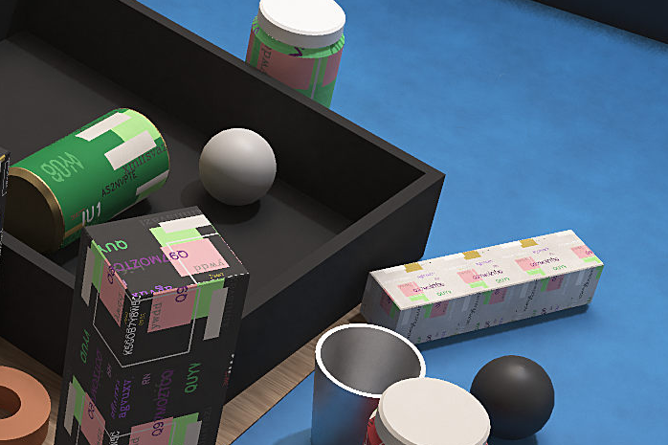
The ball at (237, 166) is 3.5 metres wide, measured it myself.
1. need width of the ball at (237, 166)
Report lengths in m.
About 0.056 metres, going by the photo. Is 3.5 metres a typo?
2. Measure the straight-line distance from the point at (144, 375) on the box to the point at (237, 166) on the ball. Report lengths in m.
0.364 metres.
